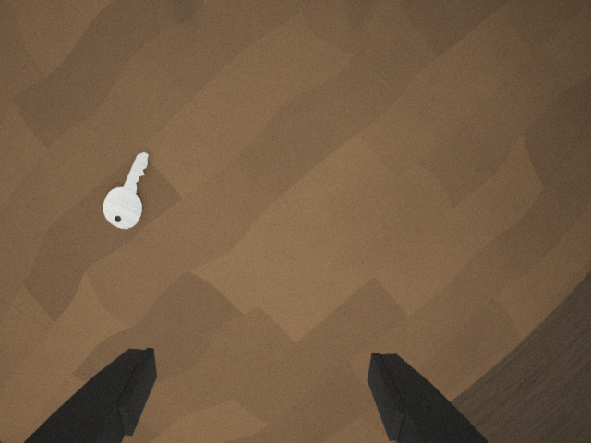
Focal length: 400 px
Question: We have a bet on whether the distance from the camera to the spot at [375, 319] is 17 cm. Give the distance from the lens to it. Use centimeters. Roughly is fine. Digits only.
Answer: 23

